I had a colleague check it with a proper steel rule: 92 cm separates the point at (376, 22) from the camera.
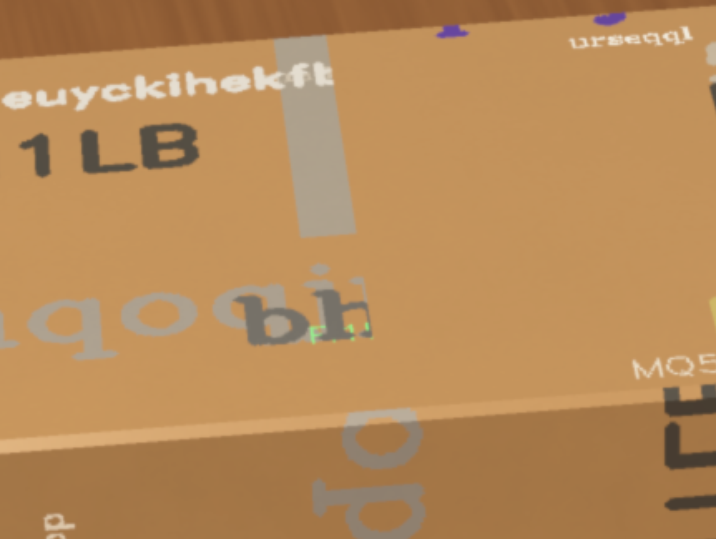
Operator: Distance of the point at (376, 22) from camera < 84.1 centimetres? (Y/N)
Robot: N
